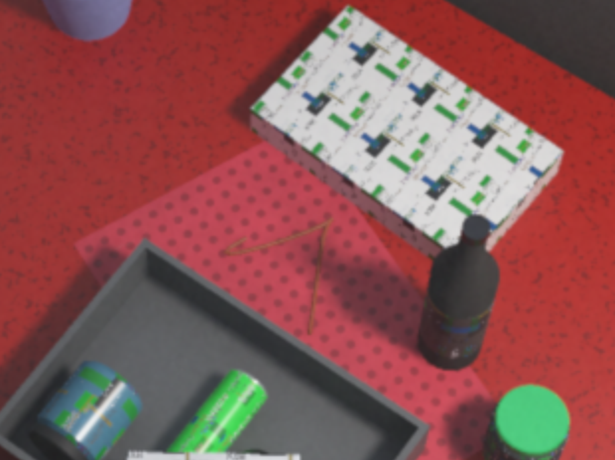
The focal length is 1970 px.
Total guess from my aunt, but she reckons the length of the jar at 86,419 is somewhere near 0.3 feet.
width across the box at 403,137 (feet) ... 0.7
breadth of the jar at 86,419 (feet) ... 0.3
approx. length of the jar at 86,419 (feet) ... 0.4
